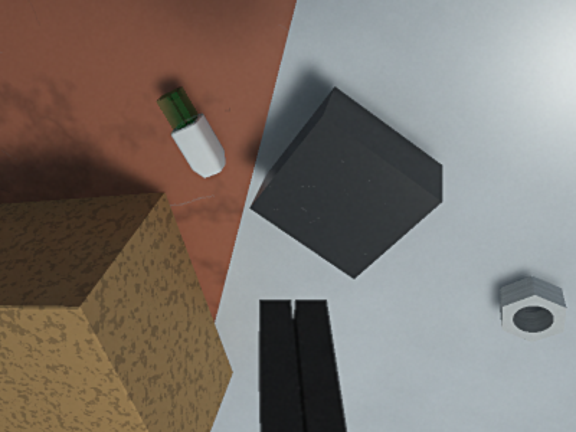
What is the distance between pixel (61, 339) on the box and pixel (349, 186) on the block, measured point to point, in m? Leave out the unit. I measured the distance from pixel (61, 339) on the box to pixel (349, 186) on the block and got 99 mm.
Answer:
0.099
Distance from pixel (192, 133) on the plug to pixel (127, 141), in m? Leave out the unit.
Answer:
0.034
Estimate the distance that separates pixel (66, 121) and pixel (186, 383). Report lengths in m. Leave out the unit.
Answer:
0.109
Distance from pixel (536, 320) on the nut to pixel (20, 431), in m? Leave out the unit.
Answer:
0.196
